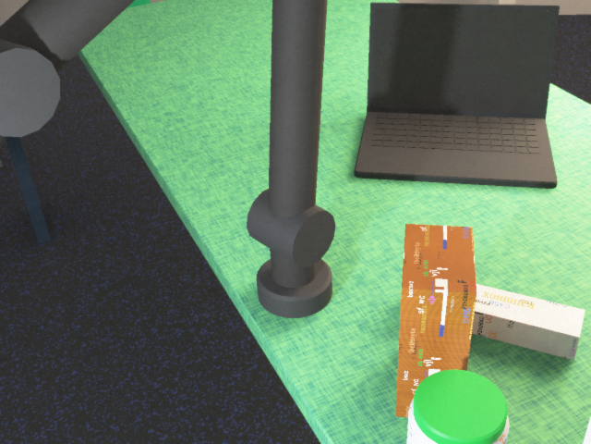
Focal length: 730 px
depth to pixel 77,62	328.1 cm
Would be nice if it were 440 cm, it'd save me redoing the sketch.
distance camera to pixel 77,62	328.1 cm
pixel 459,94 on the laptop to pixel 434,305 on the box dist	66.9 cm
